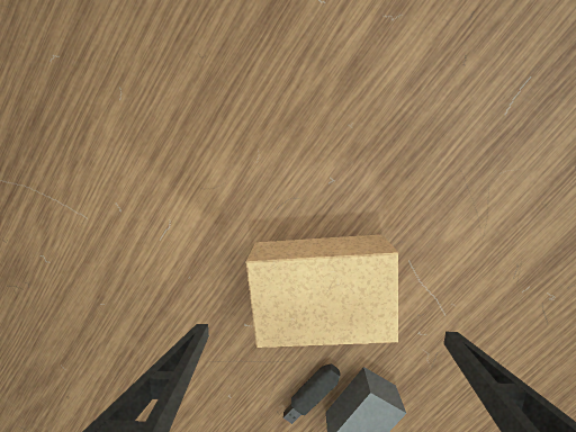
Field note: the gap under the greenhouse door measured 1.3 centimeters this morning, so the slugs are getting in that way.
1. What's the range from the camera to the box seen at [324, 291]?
~15.2 centimeters
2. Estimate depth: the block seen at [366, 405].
~18 centimeters
